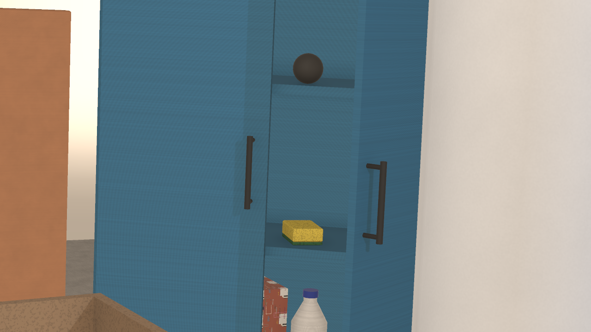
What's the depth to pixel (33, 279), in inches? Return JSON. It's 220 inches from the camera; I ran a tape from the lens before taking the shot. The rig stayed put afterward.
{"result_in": 220}

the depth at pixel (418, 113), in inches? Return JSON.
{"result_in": 117.2}

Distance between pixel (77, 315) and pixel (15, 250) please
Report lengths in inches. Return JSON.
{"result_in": 169.6}

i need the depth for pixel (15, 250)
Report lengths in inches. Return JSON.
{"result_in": 218}

